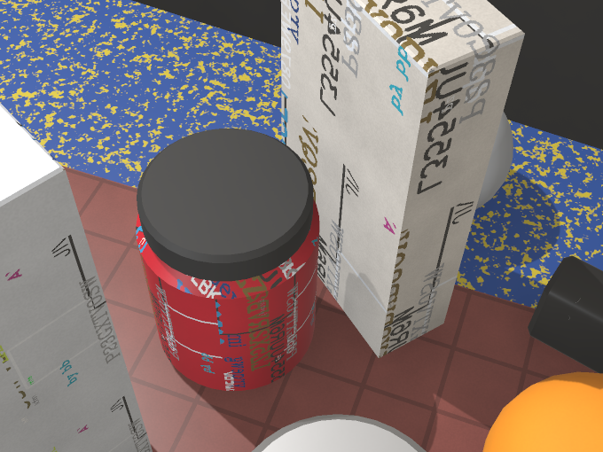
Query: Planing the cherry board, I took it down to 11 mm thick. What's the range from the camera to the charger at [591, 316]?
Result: 348 mm
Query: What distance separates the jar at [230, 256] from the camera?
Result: 290 mm
